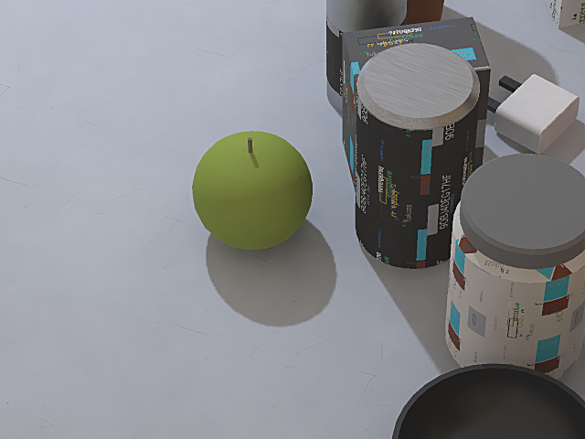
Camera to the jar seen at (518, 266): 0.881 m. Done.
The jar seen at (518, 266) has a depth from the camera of 0.881 m.
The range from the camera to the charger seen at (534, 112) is 1.071 m.
